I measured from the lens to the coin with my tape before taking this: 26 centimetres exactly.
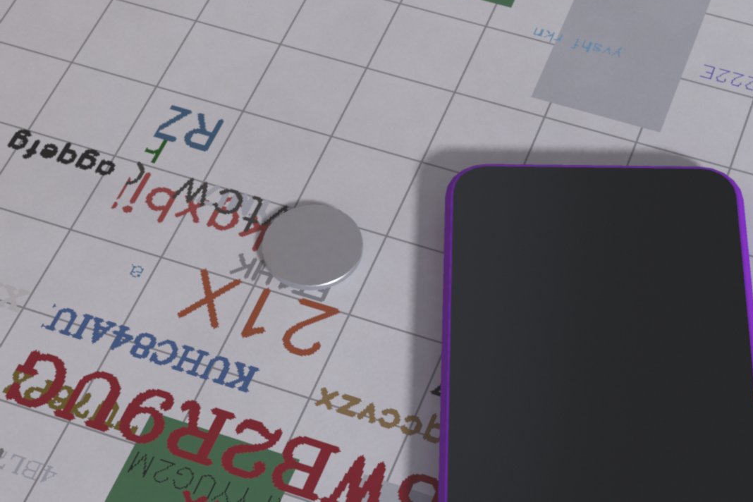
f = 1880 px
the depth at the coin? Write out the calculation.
Distance from the camera: about 26.0 cm (from the question)
So the depth is 26.0 cm.
